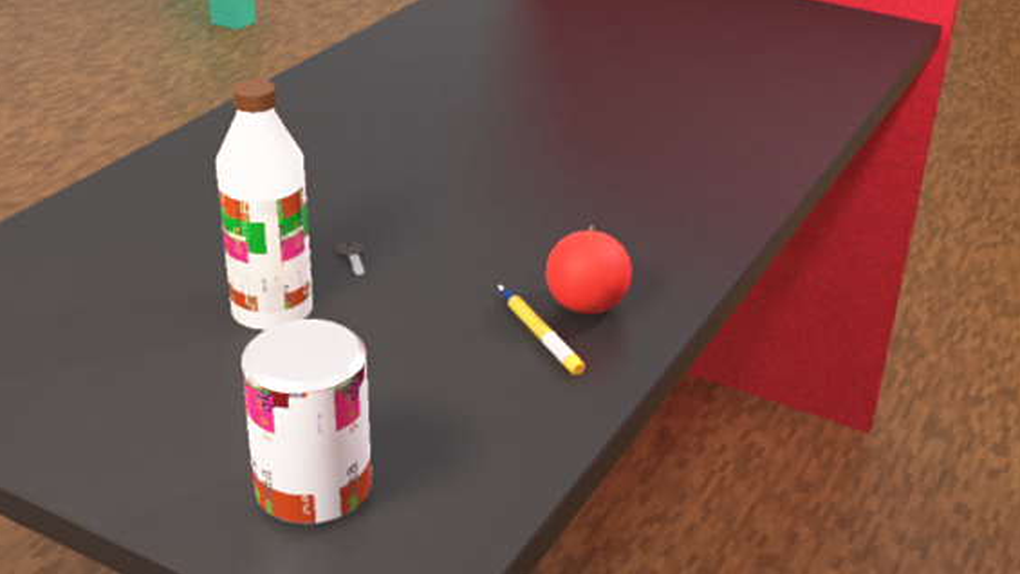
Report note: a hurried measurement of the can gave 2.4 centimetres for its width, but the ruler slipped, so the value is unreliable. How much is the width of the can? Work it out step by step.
Distance from the camera ≈ 80.0 cm
Endpoints: (248, 425), (367, 419)
Apparent size = √((367 − 248)² + (425 − 419)²) = 119 px
Focal length ≈ 1320 px
Real size = distance from the camera × apparent size ÷ focal length = 80.0 × 119 ÷ 1320 = 7.2 cm
